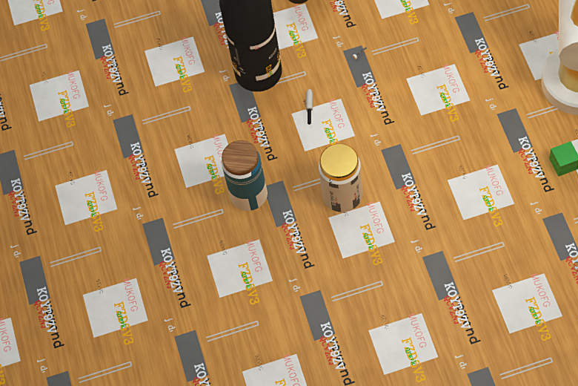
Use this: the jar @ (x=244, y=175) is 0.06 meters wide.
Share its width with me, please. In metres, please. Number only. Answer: 0.06
